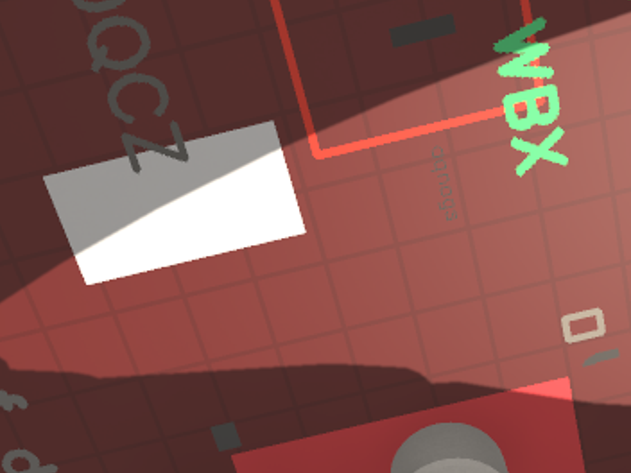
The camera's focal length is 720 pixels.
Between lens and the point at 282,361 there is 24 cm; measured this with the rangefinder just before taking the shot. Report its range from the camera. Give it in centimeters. 24 cm
